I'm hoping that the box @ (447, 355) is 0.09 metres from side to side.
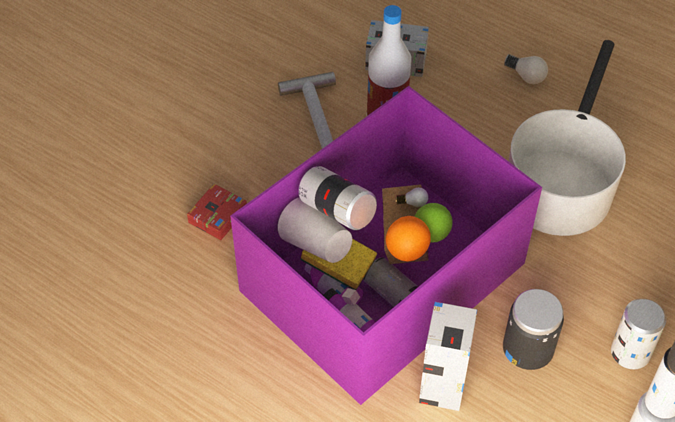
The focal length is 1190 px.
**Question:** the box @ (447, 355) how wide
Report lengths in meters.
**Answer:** 0.06 metres

